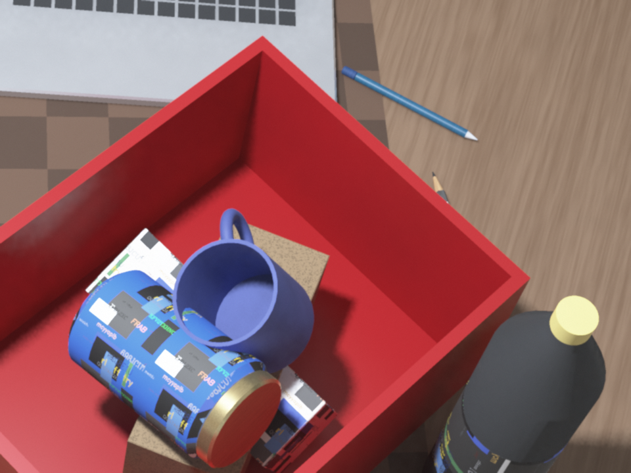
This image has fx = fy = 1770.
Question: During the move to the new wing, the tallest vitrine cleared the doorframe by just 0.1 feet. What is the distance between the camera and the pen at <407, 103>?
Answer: The camera is 5.4 feet from the pen at <407, 103>.

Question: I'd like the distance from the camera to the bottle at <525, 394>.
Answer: 4.1 feet.

